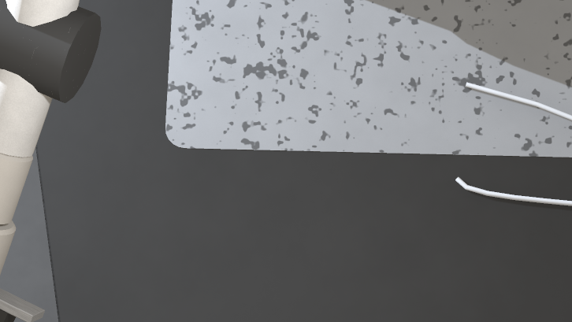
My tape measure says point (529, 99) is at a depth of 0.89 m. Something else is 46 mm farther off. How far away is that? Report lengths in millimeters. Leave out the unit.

936

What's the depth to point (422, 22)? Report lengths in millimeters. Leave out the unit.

908

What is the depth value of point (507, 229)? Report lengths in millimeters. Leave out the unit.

869

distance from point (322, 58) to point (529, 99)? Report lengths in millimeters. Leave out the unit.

134

